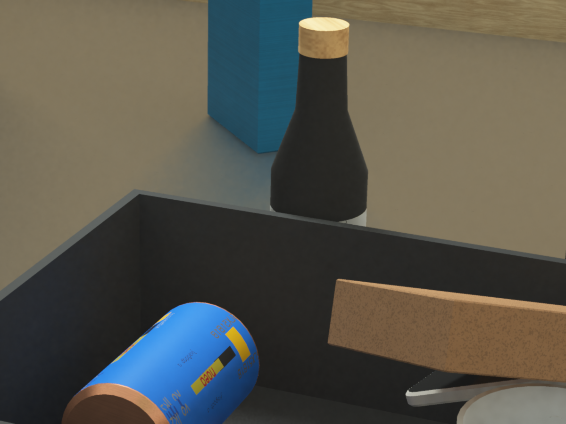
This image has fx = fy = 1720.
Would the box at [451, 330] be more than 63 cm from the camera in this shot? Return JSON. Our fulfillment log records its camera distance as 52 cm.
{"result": false}
